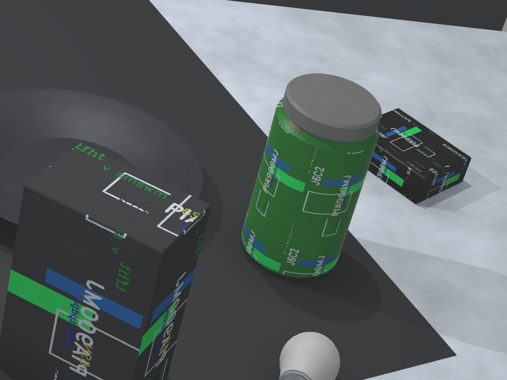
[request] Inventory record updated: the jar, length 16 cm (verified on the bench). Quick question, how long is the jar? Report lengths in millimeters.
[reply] 160 mm
